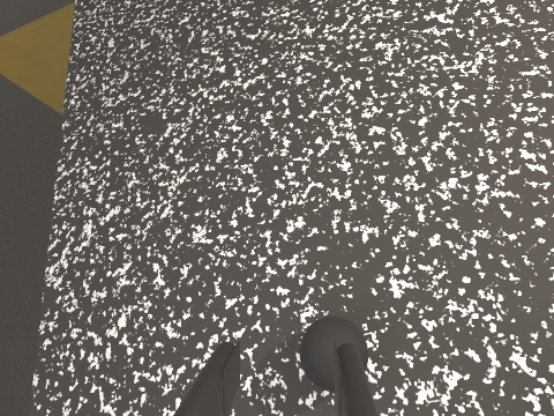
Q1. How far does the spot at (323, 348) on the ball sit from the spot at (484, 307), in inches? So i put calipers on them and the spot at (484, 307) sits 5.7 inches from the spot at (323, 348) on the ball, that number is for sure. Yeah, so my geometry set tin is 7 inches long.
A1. 5.7 inches

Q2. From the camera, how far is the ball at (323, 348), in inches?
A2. 9 inches

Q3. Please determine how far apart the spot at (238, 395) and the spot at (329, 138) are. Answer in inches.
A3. 11.1 inches

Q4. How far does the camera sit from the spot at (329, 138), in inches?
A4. 14.1 inches

